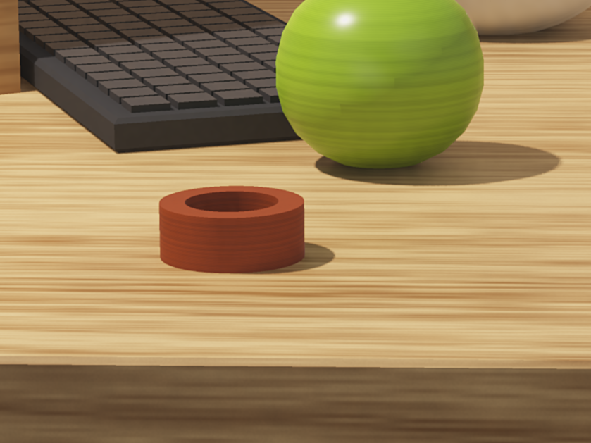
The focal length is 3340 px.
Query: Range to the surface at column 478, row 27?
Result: ~153.7 cm
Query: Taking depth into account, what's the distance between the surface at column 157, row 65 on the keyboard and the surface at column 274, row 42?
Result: ~7.4 cm
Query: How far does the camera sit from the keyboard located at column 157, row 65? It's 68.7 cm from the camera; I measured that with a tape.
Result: 68.7 cm
